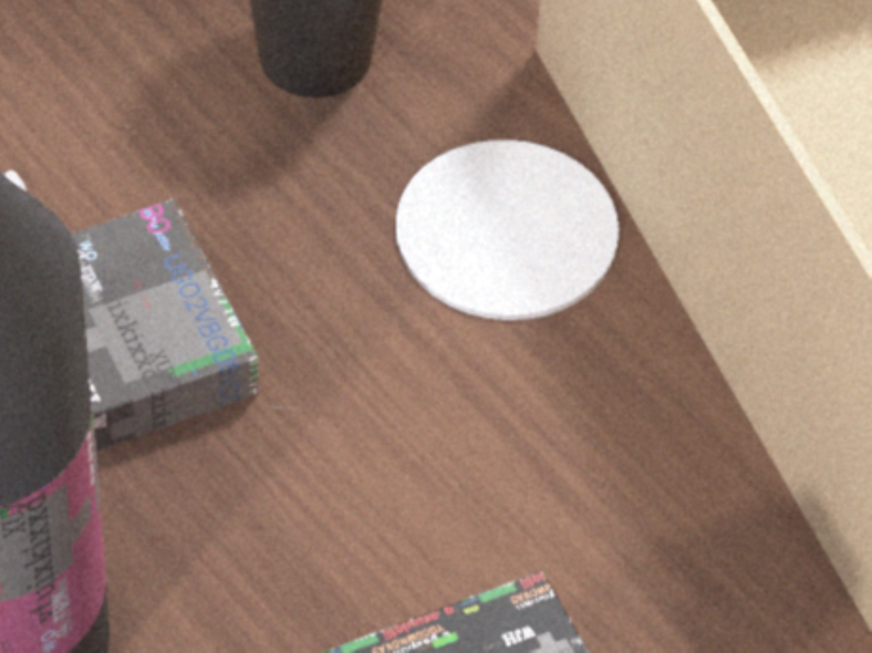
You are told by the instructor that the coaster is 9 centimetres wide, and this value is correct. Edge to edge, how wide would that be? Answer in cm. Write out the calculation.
Real size ~ 9.0 cm (from the question)
There's nothing to calculate: the width is 9.0 cm.
